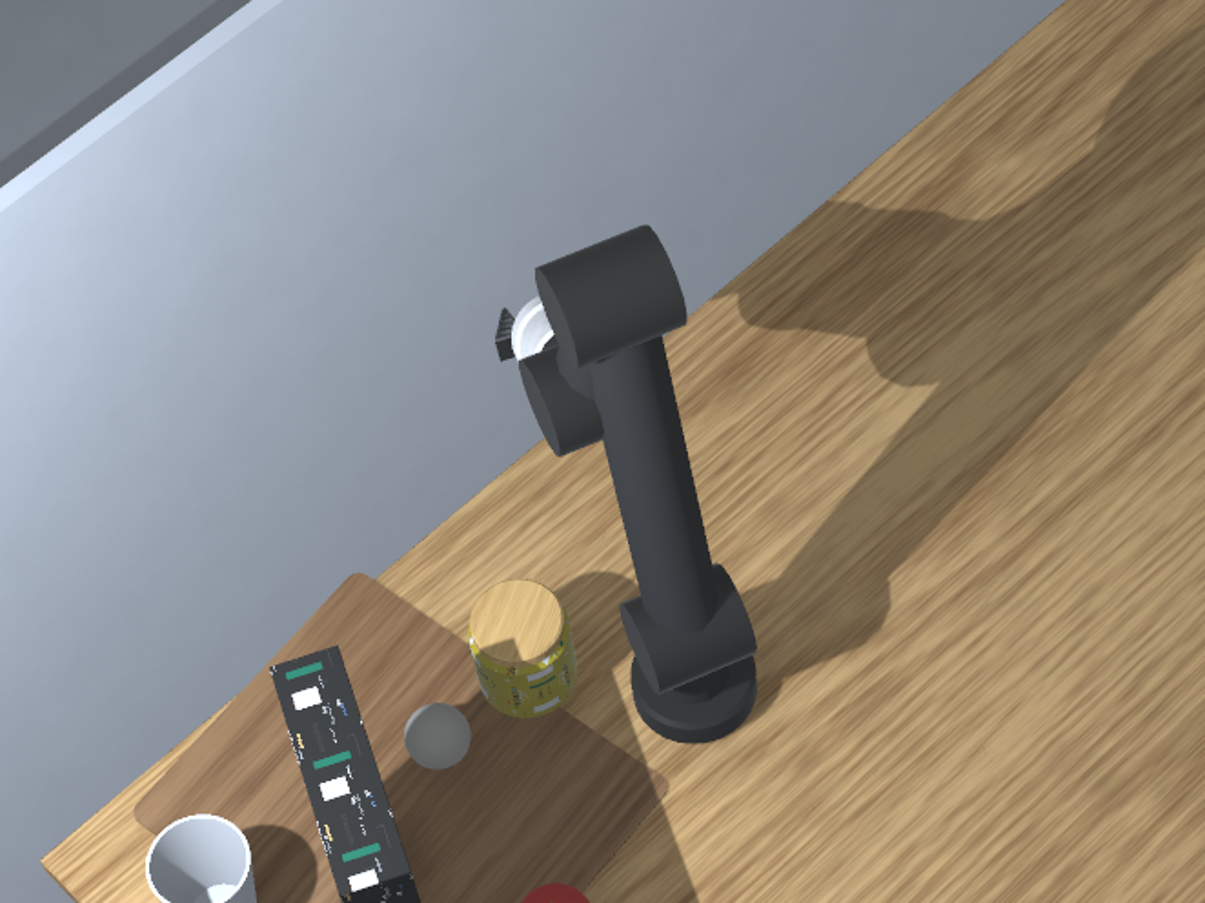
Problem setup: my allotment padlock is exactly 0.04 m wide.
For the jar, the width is 0.08 m.
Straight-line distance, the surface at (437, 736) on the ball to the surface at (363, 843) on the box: 0.33 m.
